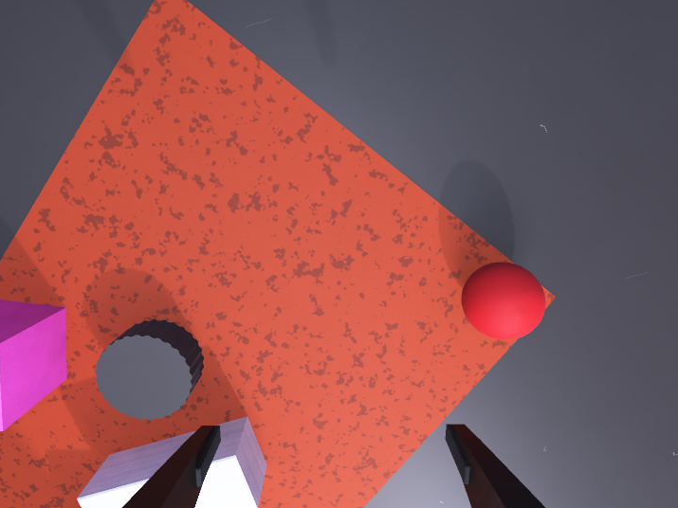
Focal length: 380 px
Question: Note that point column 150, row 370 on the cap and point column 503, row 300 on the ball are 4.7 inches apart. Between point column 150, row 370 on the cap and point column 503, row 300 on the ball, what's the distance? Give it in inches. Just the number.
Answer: 4.7

